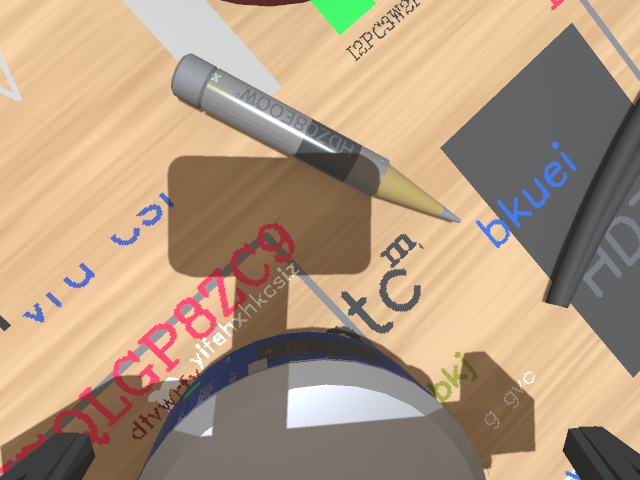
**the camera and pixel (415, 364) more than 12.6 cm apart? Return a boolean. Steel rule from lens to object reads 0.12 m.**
false

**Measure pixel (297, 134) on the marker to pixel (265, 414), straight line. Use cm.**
6.4

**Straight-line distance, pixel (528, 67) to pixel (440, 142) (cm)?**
3.6

